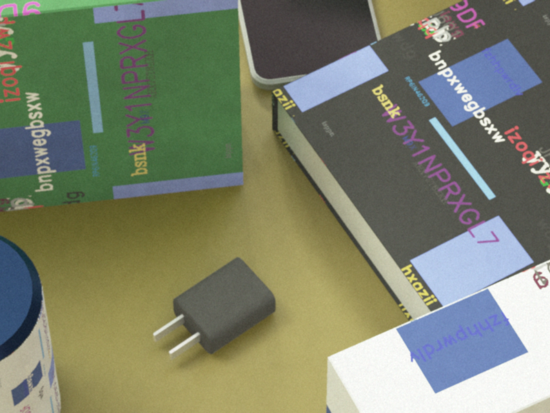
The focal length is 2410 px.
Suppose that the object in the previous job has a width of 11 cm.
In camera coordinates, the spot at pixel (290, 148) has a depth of 123 cm.
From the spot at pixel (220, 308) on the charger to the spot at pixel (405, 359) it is 12 cm.
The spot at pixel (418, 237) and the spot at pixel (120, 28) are 18 cm apart.
